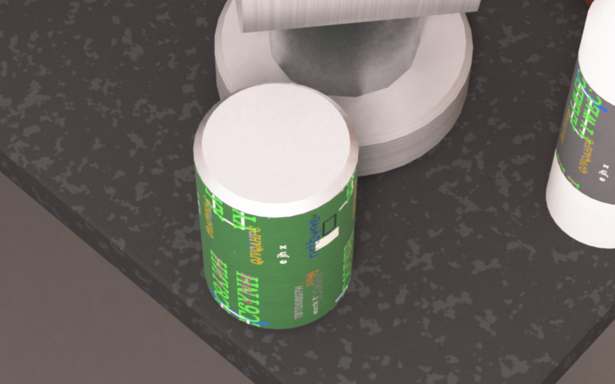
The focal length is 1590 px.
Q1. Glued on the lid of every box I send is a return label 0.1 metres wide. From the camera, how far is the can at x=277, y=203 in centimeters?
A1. 69.2

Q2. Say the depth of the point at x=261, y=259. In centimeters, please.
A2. 72.3

